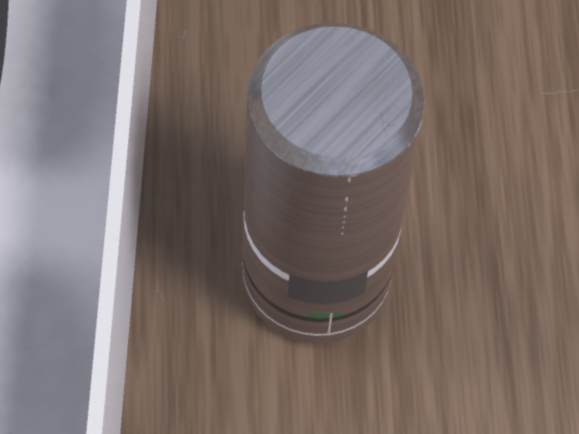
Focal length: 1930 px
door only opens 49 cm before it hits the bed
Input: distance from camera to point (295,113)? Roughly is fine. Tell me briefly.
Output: Measured from the camera, point (295,113) is 57 cm away.
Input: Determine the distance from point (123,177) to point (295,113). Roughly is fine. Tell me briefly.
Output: The vector from point (123,177) to point (295,113) has a length of 8 cm.
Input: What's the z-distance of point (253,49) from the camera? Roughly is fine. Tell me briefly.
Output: Point (253,49) has a depth from the camera of 74 cm.
